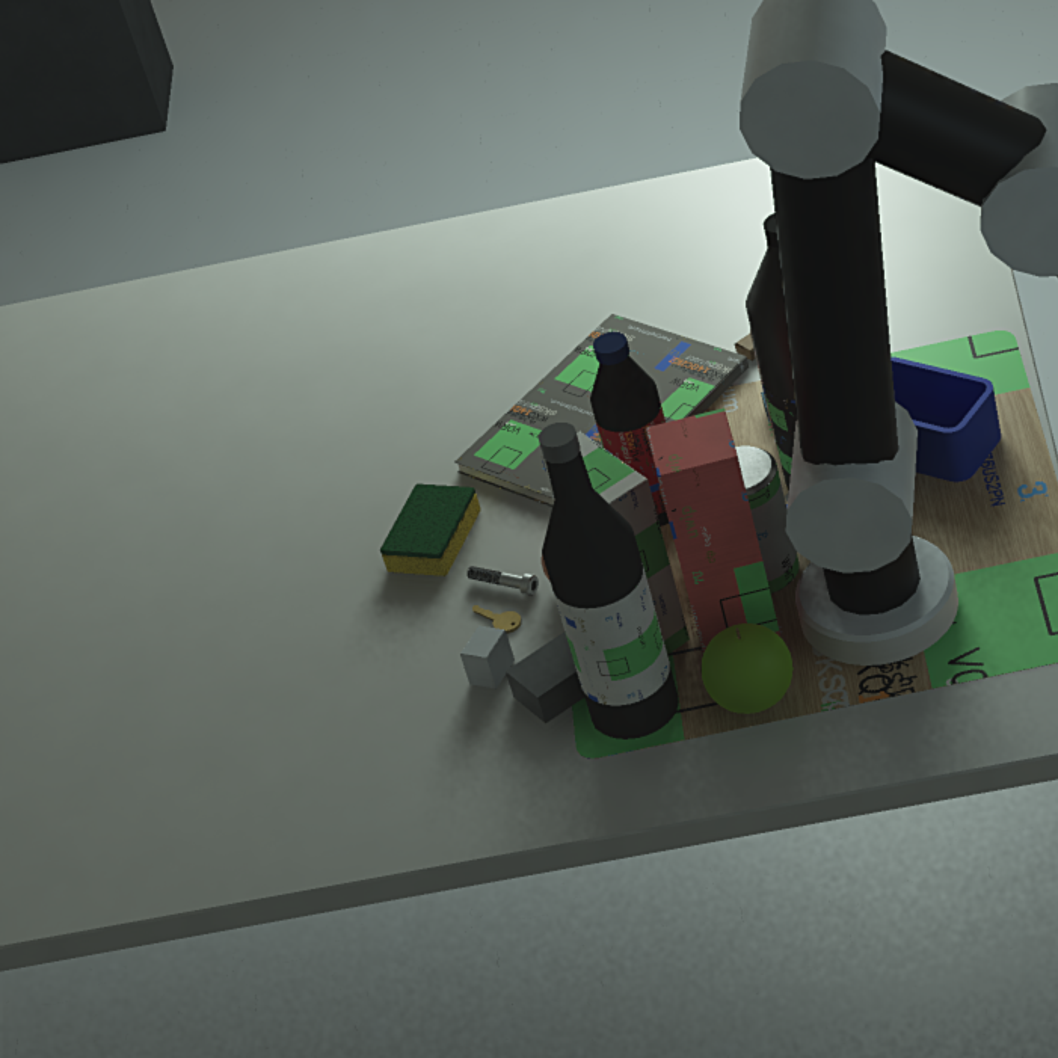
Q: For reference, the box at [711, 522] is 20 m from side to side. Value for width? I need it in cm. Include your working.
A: 20 m can't be right, so I'll go by the picture.
Depth: about 255.0 cm
Edges: (675, 541), (752, 521)
Apparent size = sqrt((752 - 675)^2 + (541 - 521)^2) = 80 px
Focal length: about 3130 px
Actual size = depth * apparent size / focal length = 255.0 * 80 / 3130 = 6.5 cm
